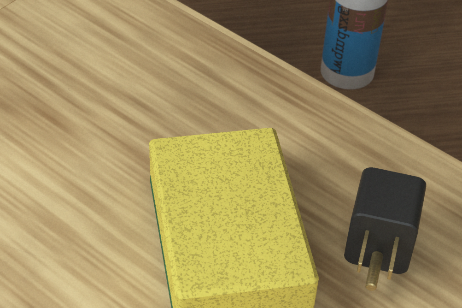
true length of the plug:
5 cm
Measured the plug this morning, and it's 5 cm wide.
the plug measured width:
5 cm
